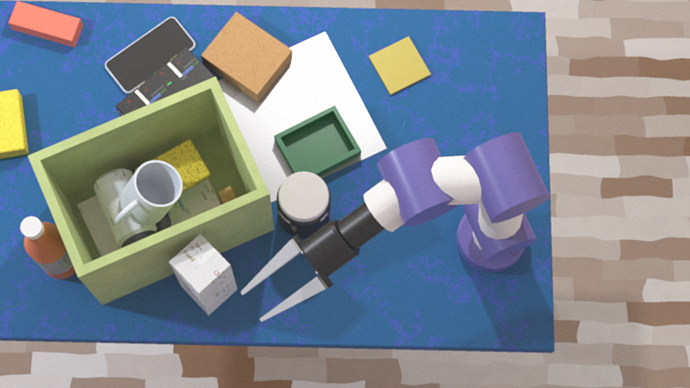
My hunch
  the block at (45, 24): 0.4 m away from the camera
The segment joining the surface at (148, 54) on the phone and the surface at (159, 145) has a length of 0.2 m.
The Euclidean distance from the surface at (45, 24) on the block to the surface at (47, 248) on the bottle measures 0.4 m.
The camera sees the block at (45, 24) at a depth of 2.1 m.
